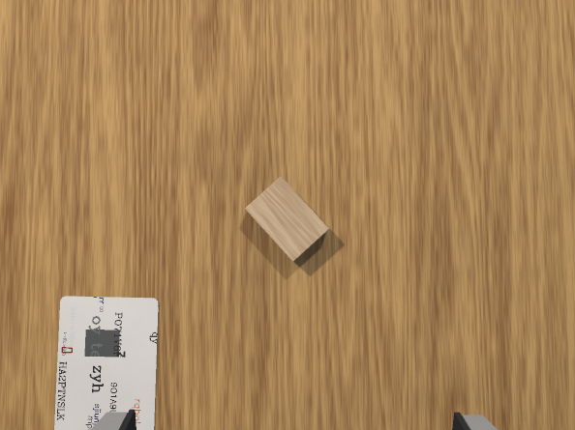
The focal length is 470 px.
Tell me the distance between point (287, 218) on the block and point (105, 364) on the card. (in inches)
5 in

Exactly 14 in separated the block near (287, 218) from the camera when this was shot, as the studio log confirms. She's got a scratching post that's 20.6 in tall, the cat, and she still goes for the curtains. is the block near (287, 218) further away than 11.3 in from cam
yep

